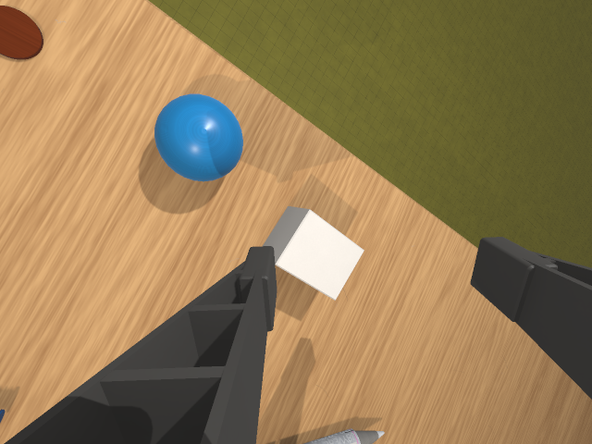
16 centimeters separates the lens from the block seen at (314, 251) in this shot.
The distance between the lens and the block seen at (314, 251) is 16 centimeters.
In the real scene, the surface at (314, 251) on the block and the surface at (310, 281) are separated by 1.9 centimeters, point to point.
